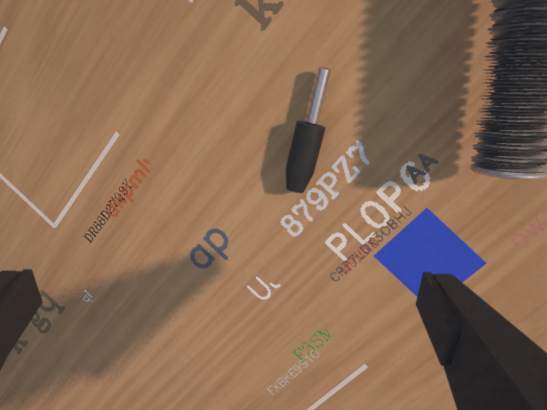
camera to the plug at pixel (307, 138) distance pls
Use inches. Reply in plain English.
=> Close to 5.5 inches.
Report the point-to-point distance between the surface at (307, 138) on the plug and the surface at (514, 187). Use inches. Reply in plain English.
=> Approximately 2.6 inches.
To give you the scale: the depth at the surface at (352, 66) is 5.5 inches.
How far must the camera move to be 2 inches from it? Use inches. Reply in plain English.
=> Going by the figure you gave, it's 3.5 inches.
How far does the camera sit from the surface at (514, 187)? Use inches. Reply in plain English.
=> 5.4 inches from the camera.
